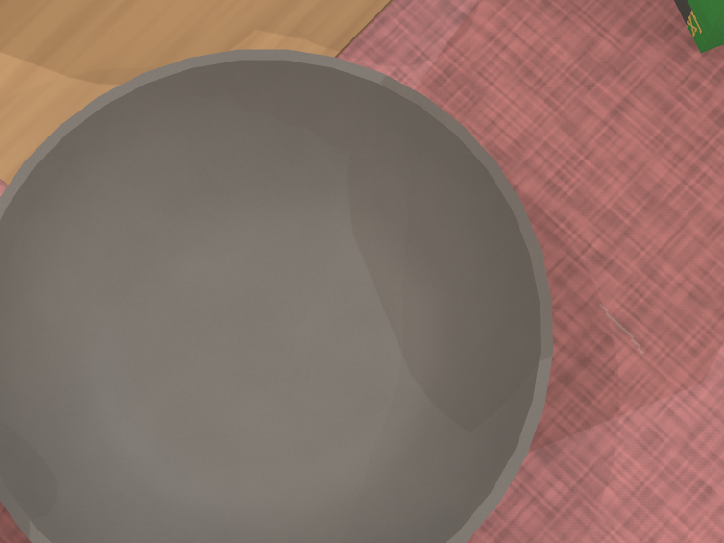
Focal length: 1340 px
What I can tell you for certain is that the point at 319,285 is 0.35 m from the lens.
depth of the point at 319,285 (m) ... 0.35
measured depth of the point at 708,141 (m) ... 0.36
